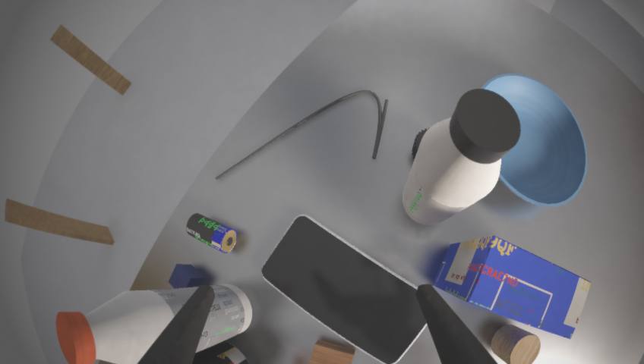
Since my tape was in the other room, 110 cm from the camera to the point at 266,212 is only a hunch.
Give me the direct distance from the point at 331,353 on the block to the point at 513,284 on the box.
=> 15.4 cm.
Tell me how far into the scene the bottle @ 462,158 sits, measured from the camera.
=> 9.8 cm.
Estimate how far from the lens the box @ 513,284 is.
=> 10.2 cm.
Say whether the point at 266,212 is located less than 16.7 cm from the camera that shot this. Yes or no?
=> No.
